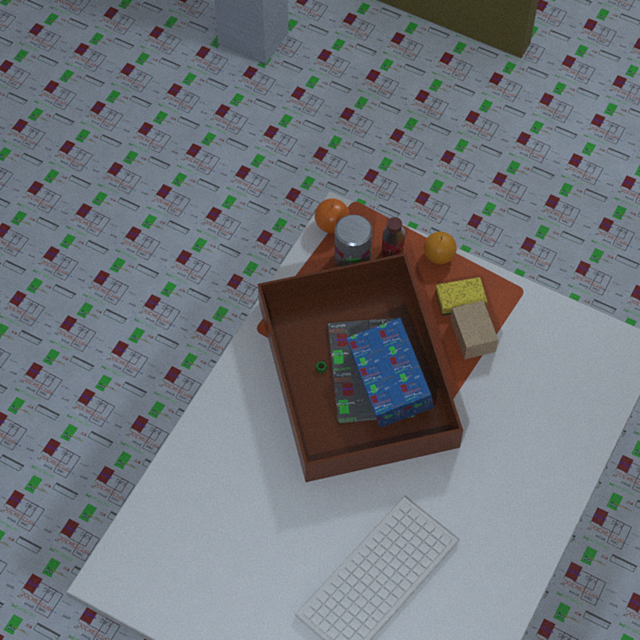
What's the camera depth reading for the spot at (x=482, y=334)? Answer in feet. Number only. 9.3
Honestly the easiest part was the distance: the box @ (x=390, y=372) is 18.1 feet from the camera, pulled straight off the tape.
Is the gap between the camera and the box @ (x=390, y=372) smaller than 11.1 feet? no
